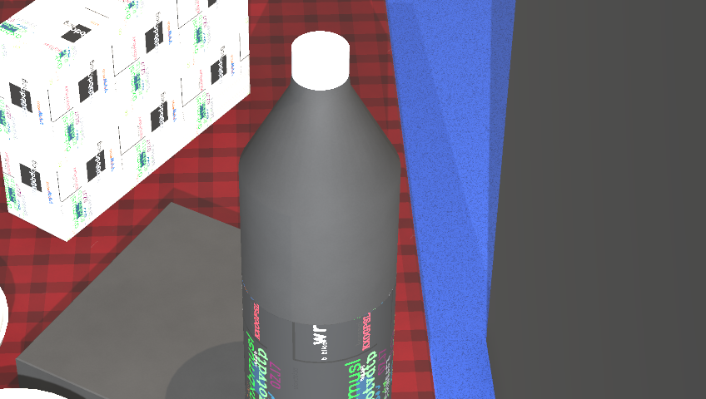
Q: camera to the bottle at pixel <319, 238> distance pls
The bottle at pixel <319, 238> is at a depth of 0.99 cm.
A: Roughly 0.993 meters. The 0.99 cm figure must have the wrong number or unit.
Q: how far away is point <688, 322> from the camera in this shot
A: 1.131 meters
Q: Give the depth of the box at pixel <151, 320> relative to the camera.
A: 1.216 meters
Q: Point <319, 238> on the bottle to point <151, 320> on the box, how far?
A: 0.256 meters
